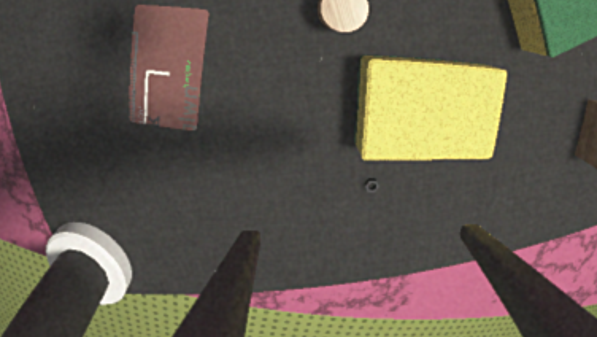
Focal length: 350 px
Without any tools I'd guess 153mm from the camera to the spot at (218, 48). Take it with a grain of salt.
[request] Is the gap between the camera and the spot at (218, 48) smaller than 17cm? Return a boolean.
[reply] false
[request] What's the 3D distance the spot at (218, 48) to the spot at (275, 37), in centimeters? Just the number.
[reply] 3.9
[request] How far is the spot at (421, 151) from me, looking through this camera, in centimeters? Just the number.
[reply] 22.1
